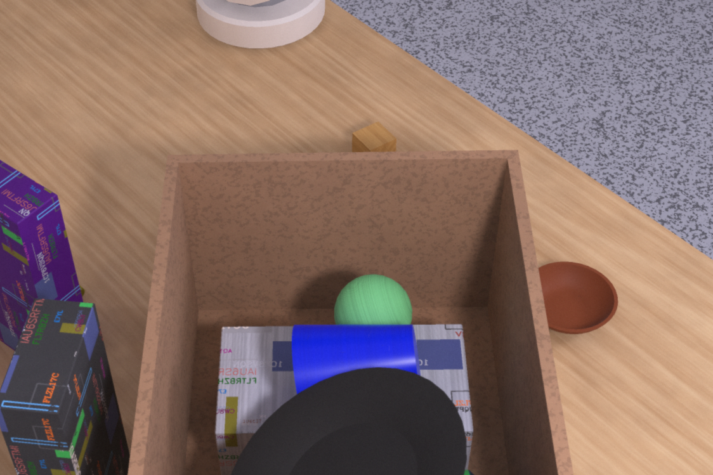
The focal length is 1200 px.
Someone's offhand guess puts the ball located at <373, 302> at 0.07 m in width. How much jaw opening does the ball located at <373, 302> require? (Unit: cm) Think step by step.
Depth ≈ 86.3 cm
Edges: (337, 299), (409, 299)
Size in the image = 409 - 337 = 72 px
Physical size = depth × size in the image / focal length = 86.3 × 72 / 1200 = 5.2 cm
